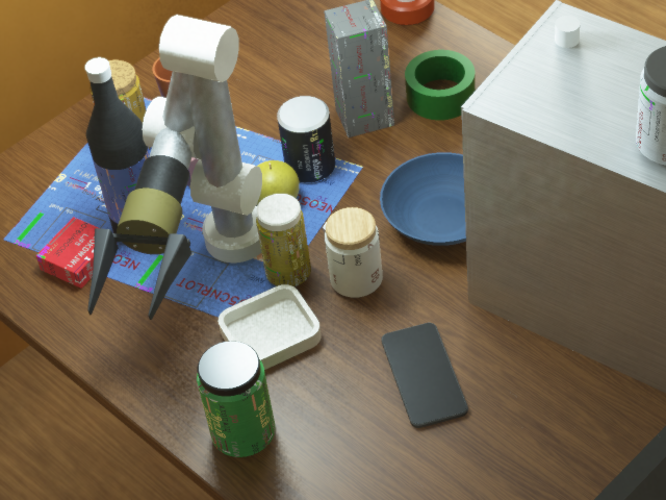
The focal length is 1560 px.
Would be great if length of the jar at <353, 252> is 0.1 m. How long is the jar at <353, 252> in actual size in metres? It's 0.12 m long.
